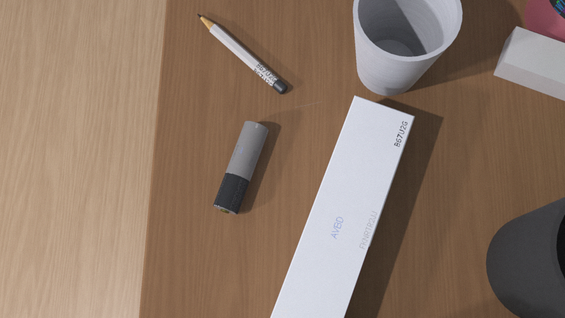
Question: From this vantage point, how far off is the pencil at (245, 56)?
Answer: Approx. 42.2 centimetres

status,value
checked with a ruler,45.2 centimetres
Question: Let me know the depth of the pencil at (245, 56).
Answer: 45.2 centimetres

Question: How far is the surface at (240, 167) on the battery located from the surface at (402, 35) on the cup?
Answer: Approx. 16.7 centimetres

